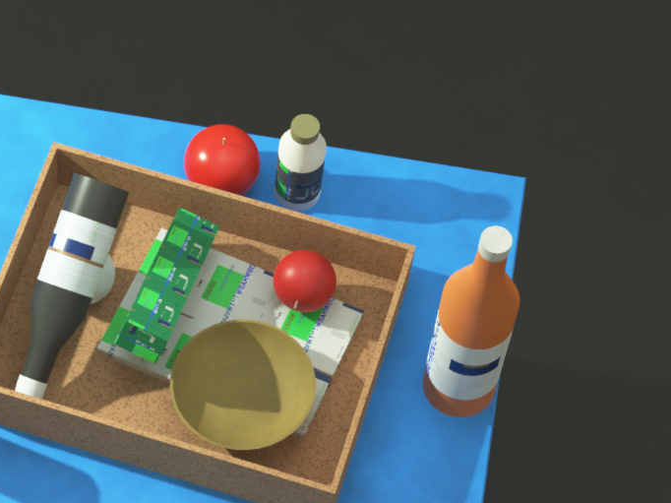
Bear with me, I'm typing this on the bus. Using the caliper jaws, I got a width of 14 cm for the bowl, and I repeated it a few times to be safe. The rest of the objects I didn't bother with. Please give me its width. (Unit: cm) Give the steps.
Physical size = 14.0 cm (as stated)
Answer: 14.0 cm
